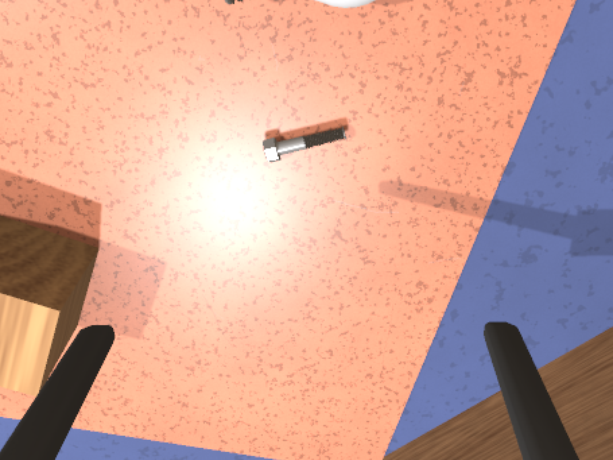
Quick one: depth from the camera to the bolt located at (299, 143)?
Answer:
about 0.214 m
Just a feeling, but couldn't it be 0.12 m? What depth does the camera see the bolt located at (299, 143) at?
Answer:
about 0.214 m
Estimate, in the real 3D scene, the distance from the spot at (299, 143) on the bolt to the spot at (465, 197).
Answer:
about 0.068 m
